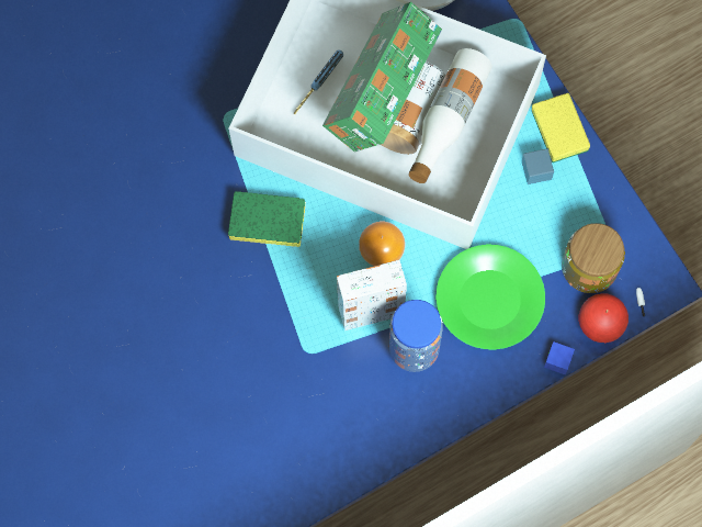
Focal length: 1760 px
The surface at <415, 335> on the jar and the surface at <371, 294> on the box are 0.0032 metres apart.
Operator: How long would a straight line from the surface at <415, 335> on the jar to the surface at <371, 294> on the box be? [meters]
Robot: That 0.0032 metres doesn't fit this picture. I'd estimate 0.09 metres.
